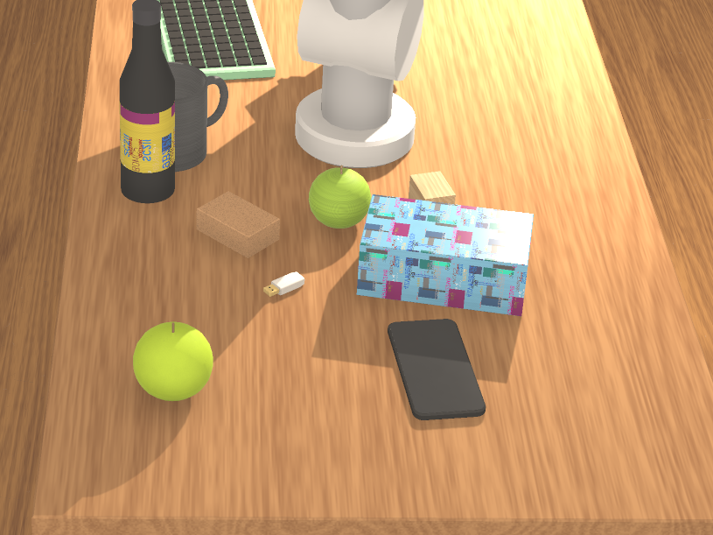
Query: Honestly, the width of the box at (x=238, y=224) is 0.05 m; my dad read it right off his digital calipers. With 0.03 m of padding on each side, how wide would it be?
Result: 0.11 m
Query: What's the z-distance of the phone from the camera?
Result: 1.63 m
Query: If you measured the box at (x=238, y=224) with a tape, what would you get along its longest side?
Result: 0.08 m
